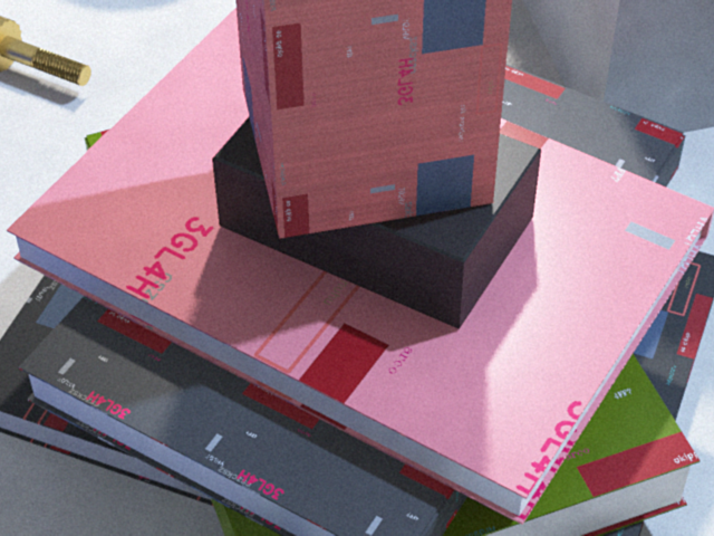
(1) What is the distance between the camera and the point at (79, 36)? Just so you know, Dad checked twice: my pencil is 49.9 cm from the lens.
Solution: 70.2 cm
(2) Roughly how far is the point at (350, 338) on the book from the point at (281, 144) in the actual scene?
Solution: 7.8 cm
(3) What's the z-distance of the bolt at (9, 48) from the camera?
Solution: 67.4 cm
